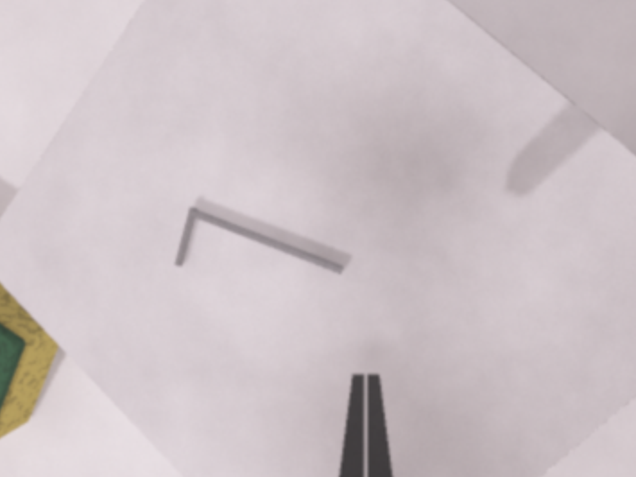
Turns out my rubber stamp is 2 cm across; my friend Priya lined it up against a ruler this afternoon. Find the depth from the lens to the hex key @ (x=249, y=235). 20.4 cm
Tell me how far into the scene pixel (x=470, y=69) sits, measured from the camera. 17.1 cm
